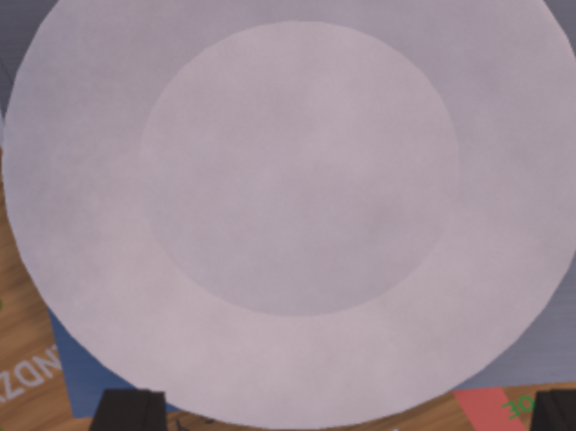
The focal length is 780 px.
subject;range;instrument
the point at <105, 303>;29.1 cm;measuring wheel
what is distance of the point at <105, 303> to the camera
29.1 cm
